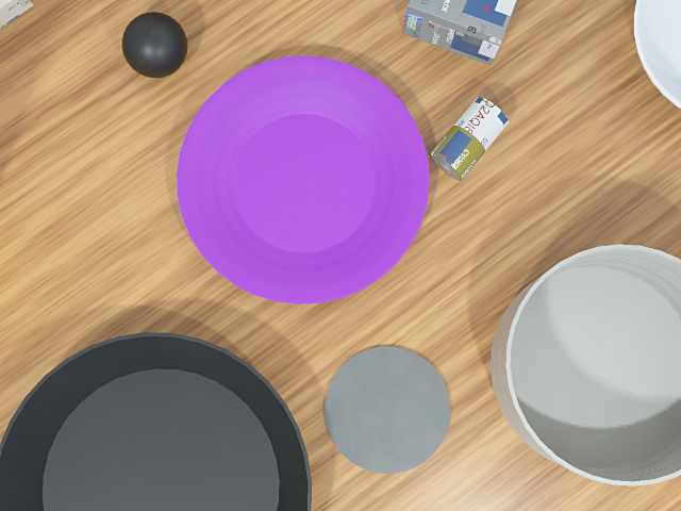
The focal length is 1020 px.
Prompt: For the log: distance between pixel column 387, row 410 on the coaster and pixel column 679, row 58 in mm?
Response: Somewhere around 377 mm.

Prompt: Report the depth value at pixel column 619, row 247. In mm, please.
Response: The depth is 732 mm.

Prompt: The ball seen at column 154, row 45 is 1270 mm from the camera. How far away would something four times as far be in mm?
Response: Going by the figure you gave, it's 5080 mm.

